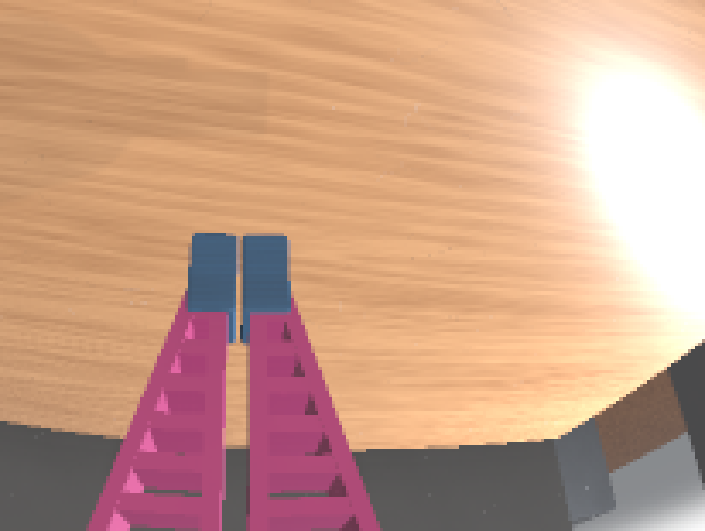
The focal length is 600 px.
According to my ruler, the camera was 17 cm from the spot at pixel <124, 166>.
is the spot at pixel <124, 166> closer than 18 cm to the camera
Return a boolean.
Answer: True
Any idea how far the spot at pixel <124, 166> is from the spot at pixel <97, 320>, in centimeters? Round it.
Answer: 10 cm
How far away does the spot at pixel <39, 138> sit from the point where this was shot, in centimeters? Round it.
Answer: 16 cm
